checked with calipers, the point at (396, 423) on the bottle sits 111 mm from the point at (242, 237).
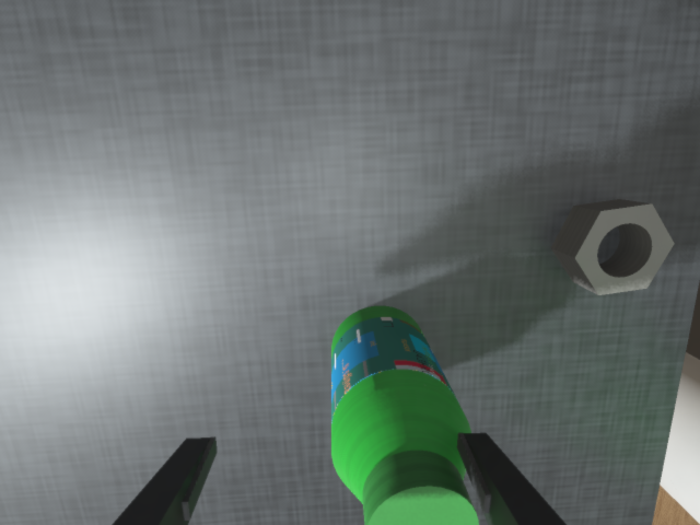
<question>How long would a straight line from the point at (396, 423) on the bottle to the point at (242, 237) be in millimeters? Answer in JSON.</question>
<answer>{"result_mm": 111}</answer>
